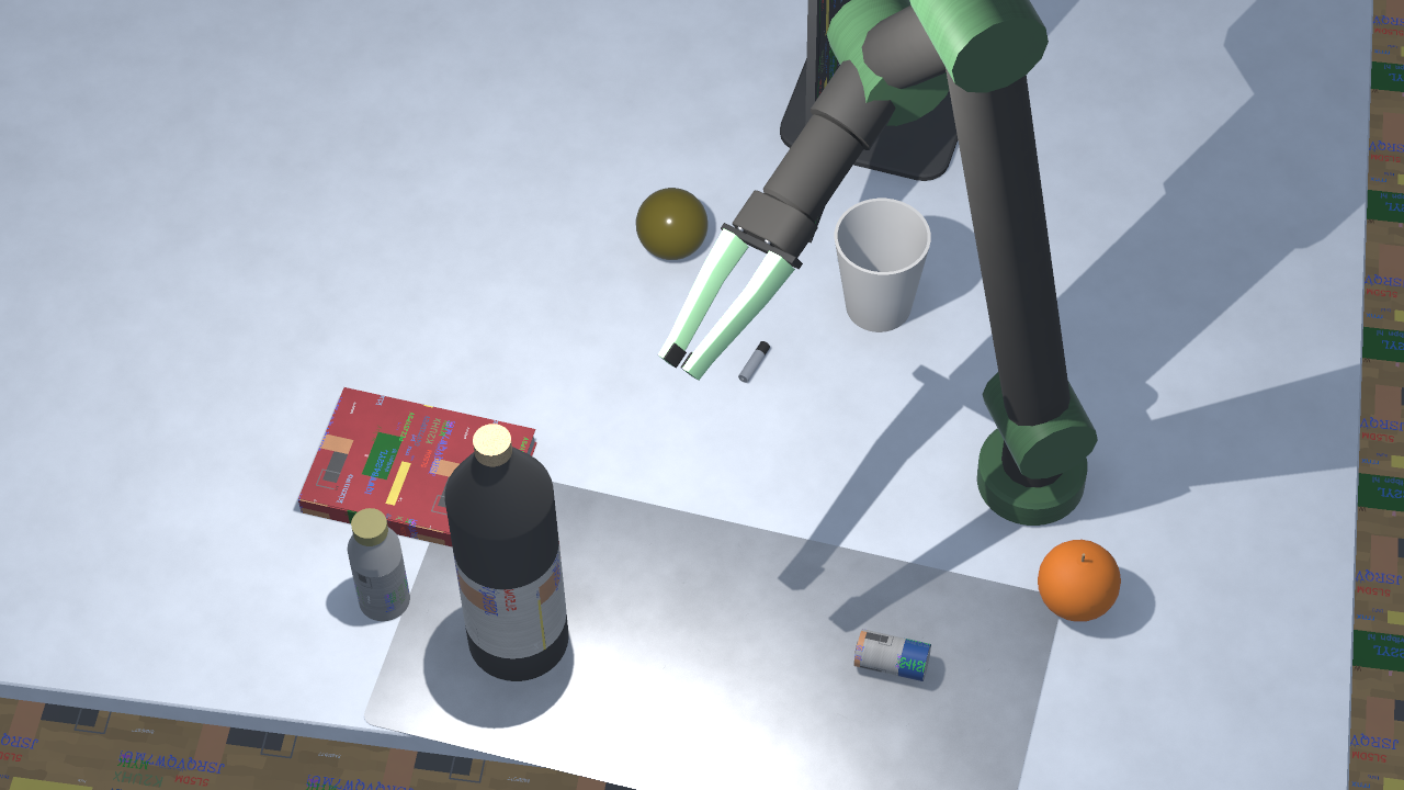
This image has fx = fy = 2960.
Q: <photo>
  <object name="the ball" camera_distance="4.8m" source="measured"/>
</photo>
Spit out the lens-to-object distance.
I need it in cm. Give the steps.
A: Depth ≈ 480.0 cm (from the question)
So the depth is 480.0 cm.
